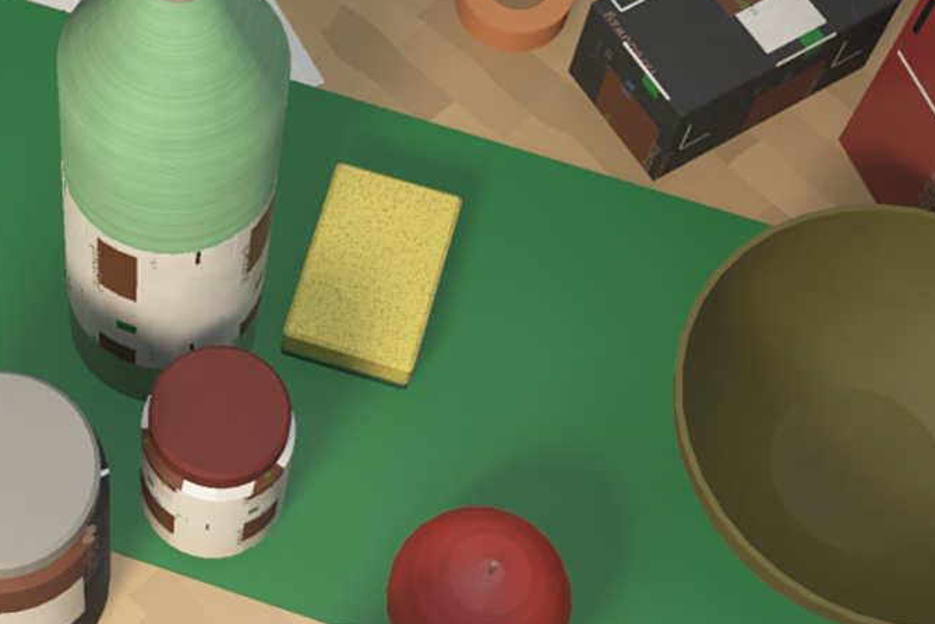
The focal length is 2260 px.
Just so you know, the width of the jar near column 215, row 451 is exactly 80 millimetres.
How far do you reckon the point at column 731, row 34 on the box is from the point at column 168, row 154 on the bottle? 468 millimetres
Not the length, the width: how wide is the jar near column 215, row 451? 80 millimetres
